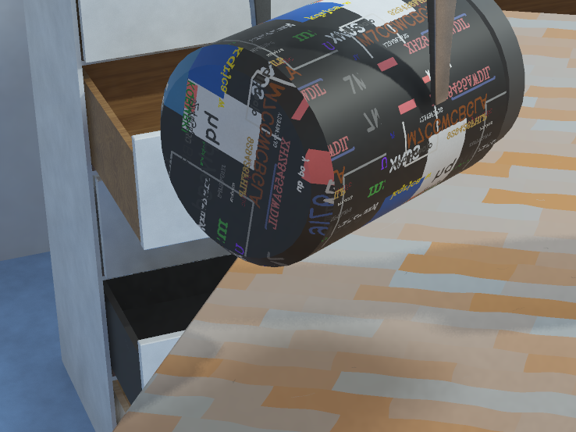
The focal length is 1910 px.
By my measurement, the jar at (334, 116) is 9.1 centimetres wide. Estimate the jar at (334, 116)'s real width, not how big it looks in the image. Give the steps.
True span: about 9.1 cm (as stated)
So the width is 9.1 cm.
